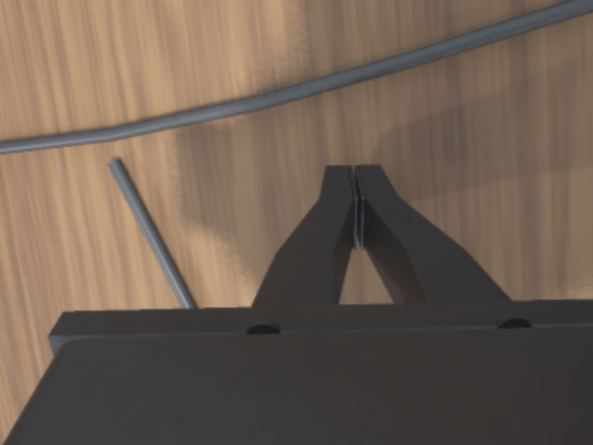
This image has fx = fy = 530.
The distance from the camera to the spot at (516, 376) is 6 centimetres.
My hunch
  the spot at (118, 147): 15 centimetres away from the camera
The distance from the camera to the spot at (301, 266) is 9 centimetres.
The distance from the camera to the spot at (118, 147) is 16 centimetres.
